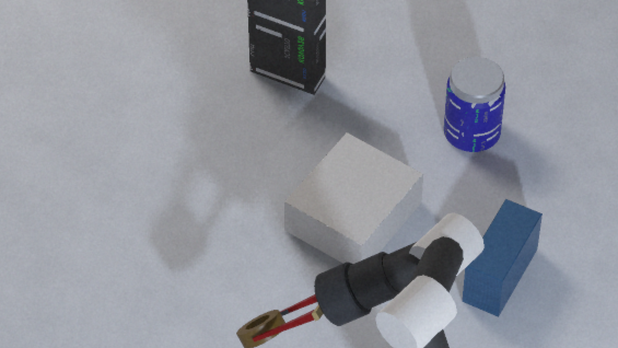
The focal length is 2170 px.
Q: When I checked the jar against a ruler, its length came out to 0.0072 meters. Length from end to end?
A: It looks closer to 0.13 meters, so I'd double-check that 0.0072 meters.
